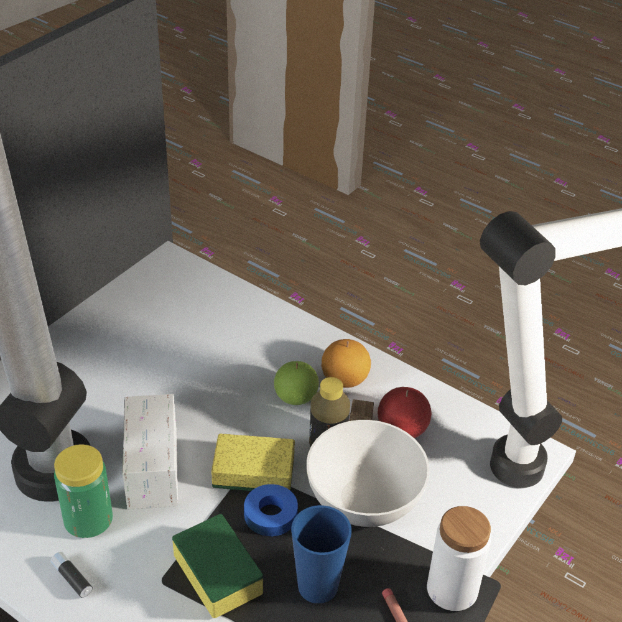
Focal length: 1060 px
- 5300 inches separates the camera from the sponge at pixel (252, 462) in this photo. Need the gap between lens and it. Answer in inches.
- About 54.9 inches, going by the photo. Is 5300 inches a typo?
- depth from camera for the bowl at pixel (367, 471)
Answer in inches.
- 56.1 inches
